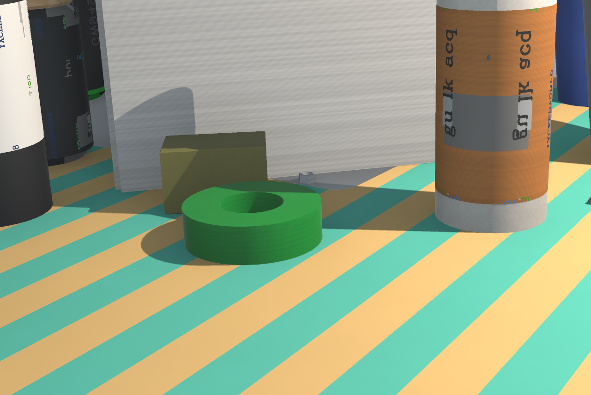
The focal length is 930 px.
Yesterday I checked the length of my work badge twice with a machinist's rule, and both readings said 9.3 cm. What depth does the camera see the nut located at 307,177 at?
About 54.2 cm.

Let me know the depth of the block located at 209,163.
About 49.5 cm.

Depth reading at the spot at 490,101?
About 43.7 cm.

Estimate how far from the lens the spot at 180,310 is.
About 38.9 cm.

